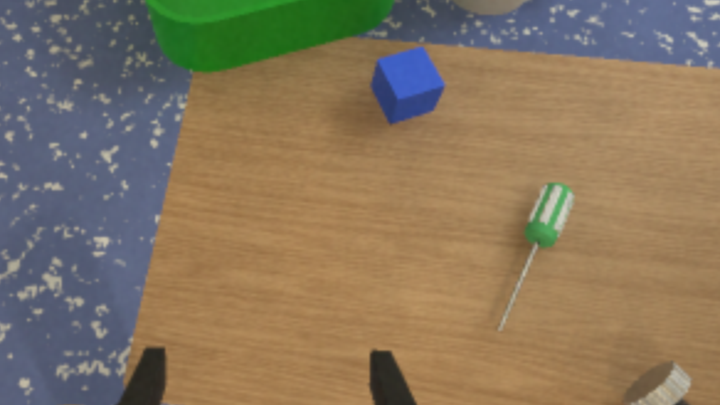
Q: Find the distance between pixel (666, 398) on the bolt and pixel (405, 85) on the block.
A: around 24.3 cm
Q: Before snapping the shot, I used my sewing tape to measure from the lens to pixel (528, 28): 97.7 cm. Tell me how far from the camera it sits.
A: 97.7 cm
